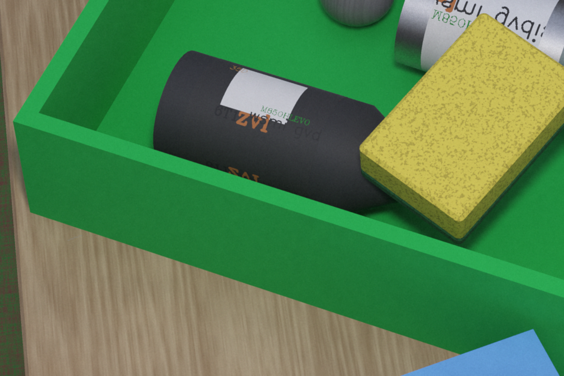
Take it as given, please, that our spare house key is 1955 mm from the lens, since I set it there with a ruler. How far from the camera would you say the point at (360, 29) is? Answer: approx. 1327 mm
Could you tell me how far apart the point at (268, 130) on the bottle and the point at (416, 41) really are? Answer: approx. 103 mm
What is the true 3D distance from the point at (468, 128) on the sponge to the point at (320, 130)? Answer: approx. 77 mm
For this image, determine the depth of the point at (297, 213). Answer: approx. 1162 mm
